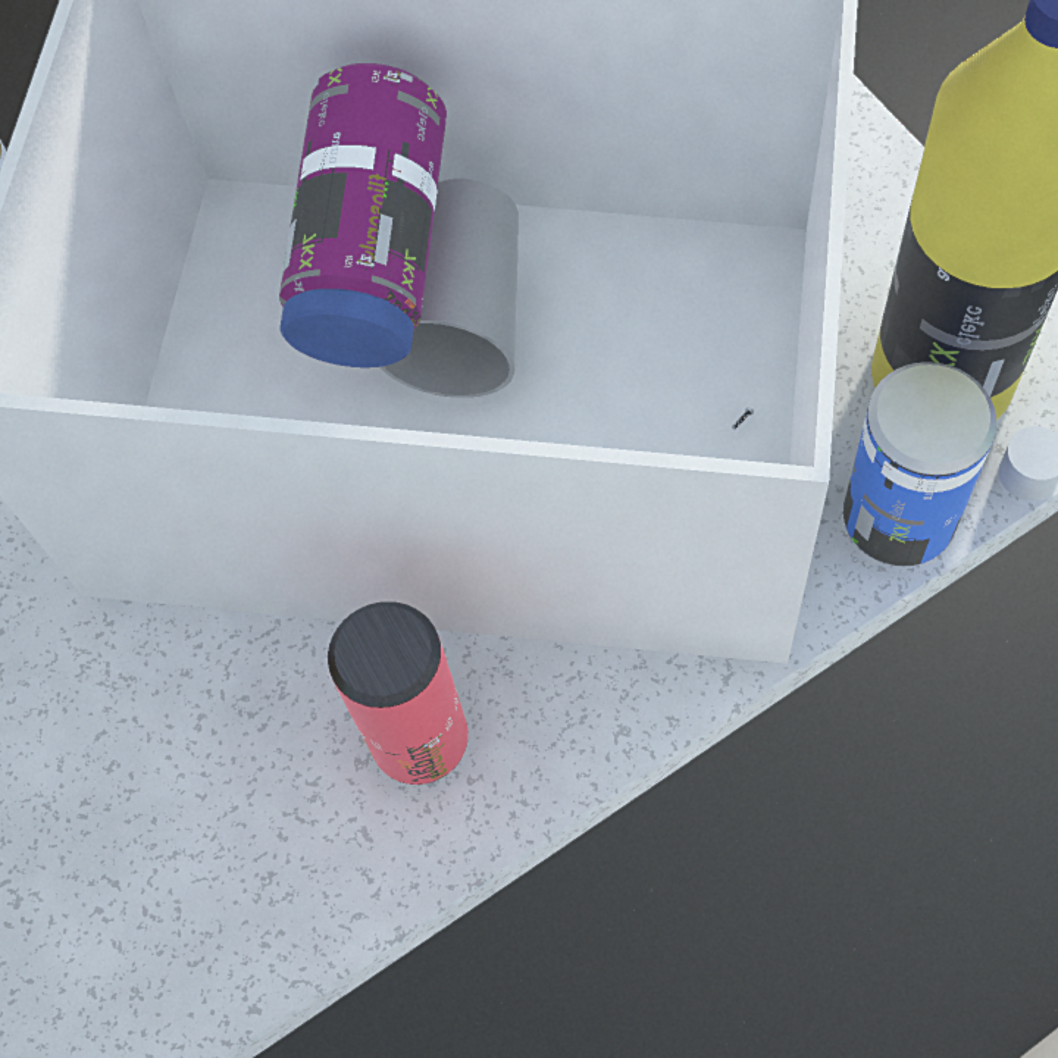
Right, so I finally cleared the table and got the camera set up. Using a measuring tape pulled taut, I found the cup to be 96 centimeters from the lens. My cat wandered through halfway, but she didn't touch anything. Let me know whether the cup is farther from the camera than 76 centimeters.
yes

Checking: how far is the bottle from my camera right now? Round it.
The depth is 80 centimeters.

